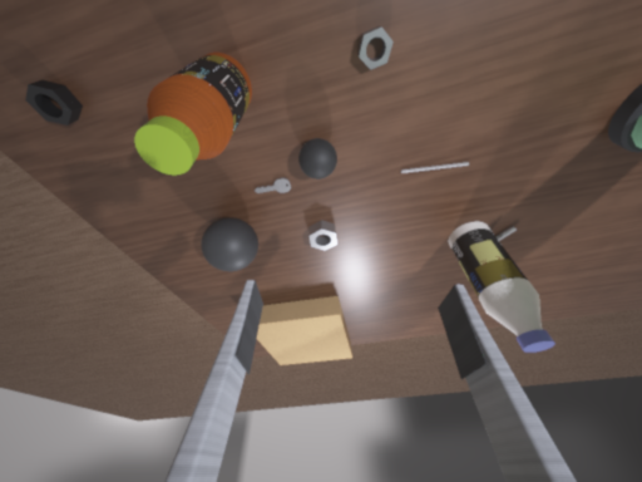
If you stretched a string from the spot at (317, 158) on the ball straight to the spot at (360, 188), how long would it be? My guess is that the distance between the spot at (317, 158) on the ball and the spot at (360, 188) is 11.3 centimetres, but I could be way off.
The direct distance between the spot at (317, 158) on the ball and the spot at (360, 188) works out to 9.4 centimetres.

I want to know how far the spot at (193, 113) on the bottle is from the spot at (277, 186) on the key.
In the real scene, the spot at (193, 113) on the bottle and the spot at (277, 186) on the key are separated by 16.8 centimetres, point to point.

